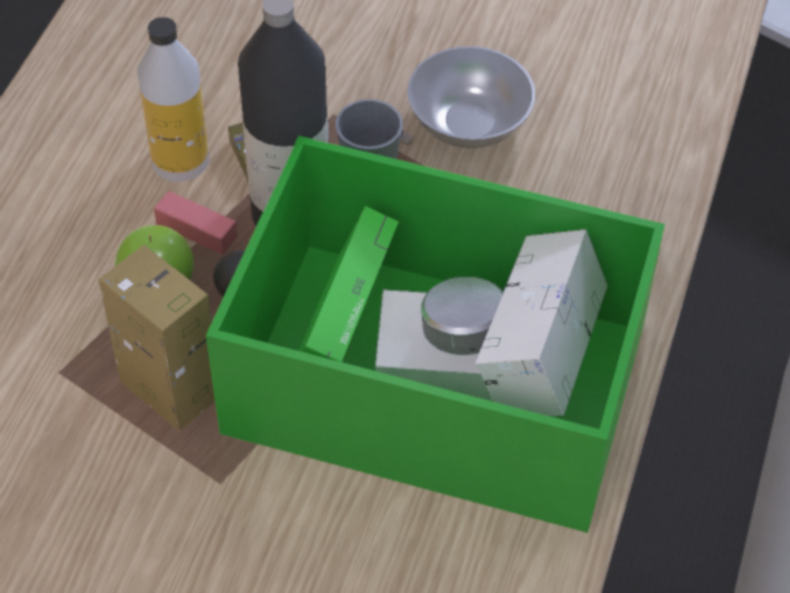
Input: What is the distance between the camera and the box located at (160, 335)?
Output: 5.1 ft
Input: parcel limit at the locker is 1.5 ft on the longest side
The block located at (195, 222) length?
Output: 0.3 ft
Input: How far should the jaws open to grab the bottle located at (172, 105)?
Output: 0.2 ft
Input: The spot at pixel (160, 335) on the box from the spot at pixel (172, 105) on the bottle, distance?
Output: 1.1 ft
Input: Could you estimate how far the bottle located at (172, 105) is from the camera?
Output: 5.9 ft
